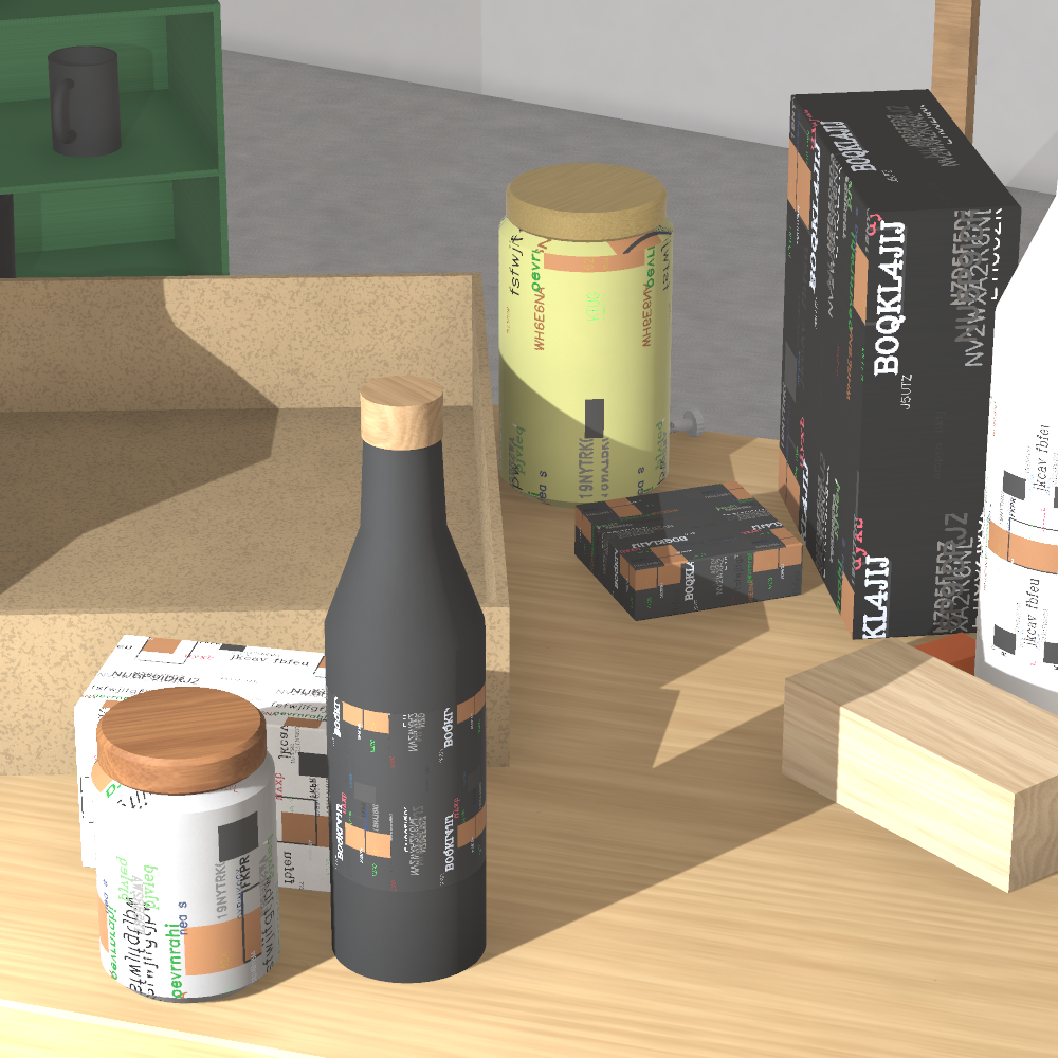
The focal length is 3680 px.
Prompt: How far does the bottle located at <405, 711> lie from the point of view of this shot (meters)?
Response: 1.35 m

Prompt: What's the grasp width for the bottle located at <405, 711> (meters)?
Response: 0.06 m

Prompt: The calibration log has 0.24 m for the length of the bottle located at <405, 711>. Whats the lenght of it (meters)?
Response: 0.24 m

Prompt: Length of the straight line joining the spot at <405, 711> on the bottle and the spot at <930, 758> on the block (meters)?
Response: 0.25 m

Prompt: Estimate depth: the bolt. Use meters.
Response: 1.92 m

